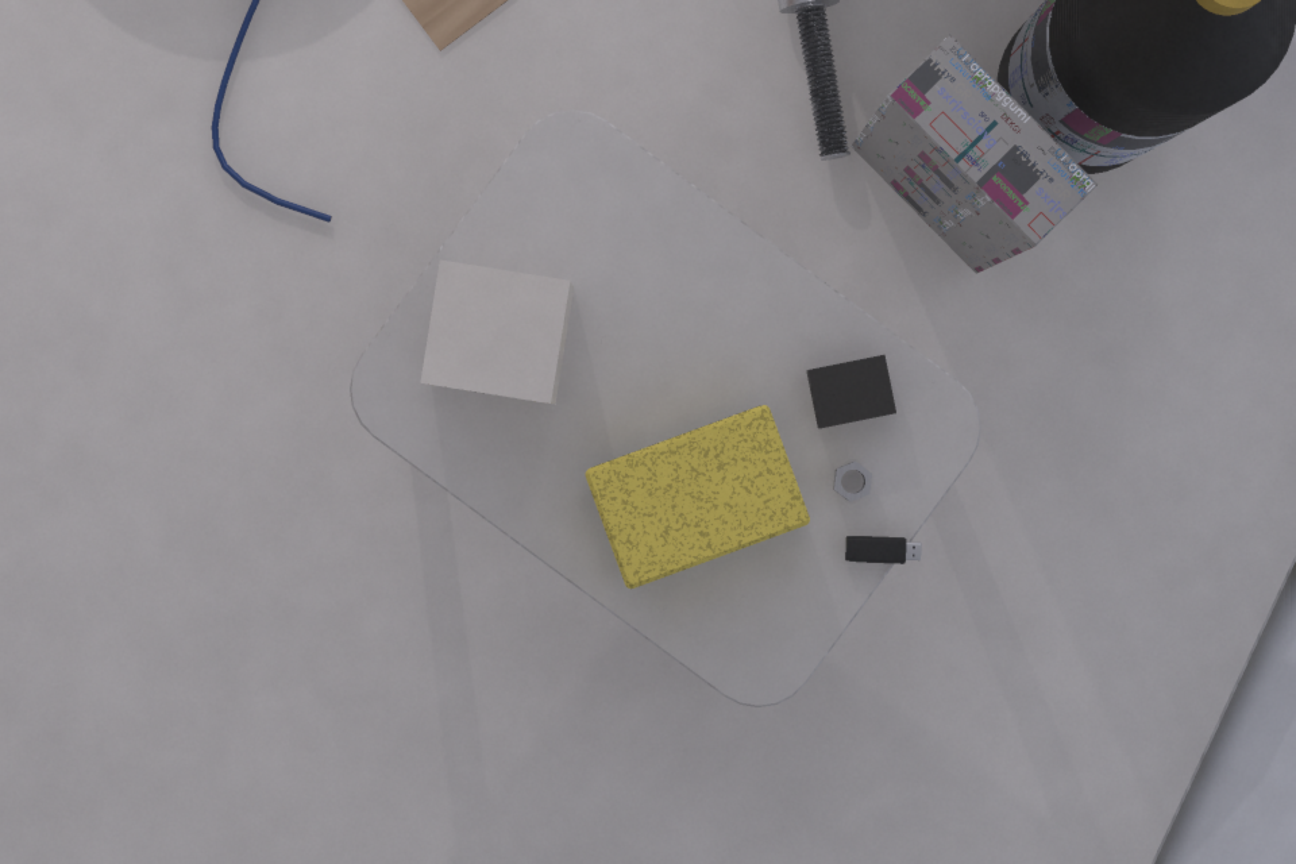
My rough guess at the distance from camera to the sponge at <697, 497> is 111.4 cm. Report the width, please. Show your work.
Distance: about 103.6 cm
Edges: (675, 436), (719, 555)
Size in pixels = sqrt((719 - 675)^2 + (555 - 436)^2) = 127 px
Focal length: about 2370 px
Actual size = distance * size in pixels / focal length = 103.6 * 127 / 2370 = 5.6 cm
